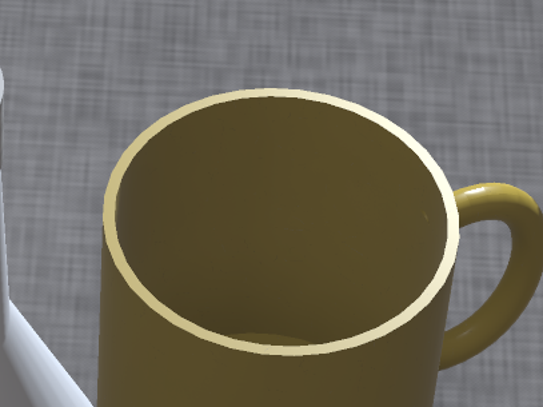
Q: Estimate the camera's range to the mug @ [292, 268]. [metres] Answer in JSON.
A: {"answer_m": 0.888}
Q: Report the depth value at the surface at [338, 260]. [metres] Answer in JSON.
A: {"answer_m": 0.88}
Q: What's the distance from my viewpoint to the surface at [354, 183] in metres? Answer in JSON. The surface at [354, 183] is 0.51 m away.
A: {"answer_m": 0.51}
